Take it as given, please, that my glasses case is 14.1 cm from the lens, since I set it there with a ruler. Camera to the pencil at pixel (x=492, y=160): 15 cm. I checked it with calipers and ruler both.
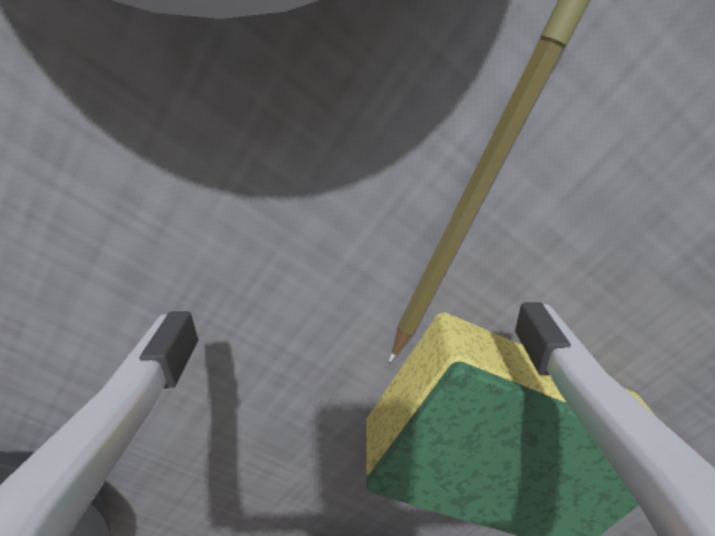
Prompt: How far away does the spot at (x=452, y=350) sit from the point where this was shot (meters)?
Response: 0.165m

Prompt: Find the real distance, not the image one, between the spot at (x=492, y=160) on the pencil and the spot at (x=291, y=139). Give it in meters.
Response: 0.078m

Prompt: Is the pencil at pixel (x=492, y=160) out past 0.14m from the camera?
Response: Yes

